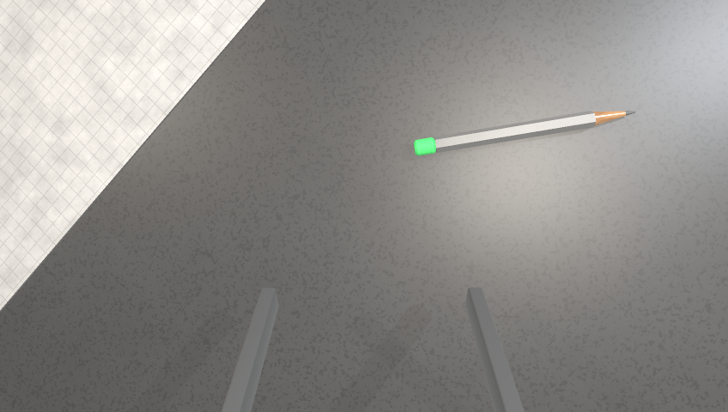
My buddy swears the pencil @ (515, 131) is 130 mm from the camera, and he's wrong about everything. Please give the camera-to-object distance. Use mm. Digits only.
174
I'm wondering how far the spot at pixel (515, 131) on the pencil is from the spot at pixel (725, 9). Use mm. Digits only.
99
